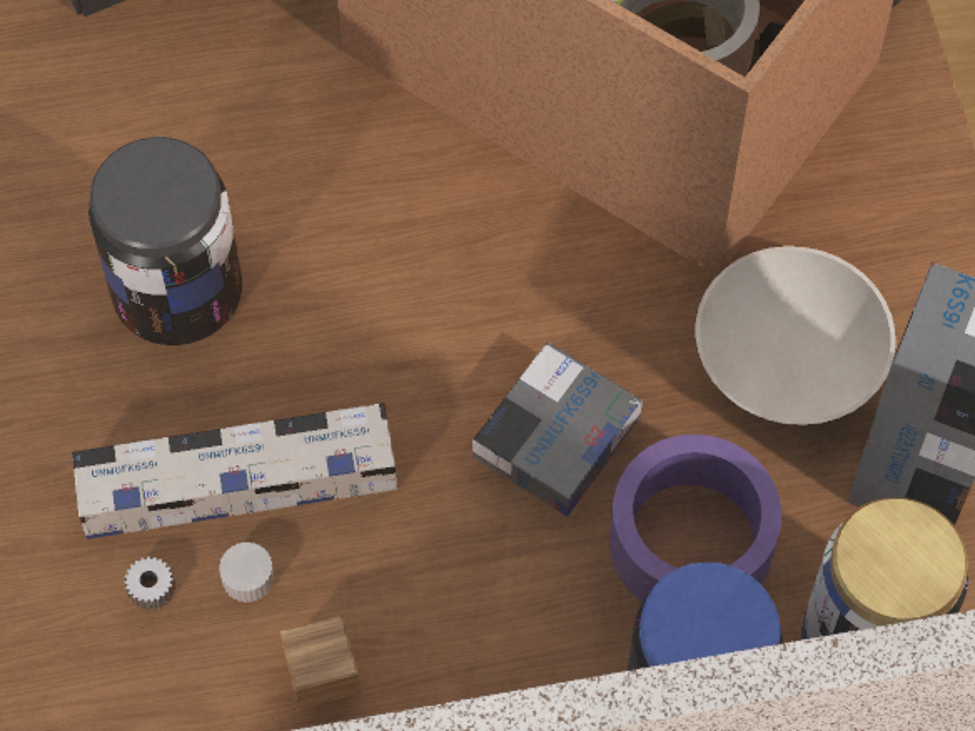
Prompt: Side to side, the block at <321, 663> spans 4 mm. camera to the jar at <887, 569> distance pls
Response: 137 centimetres.

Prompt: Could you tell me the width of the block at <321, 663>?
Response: Roughly 4 centimetres. The 4 mm figure must have the wrong number or unit.

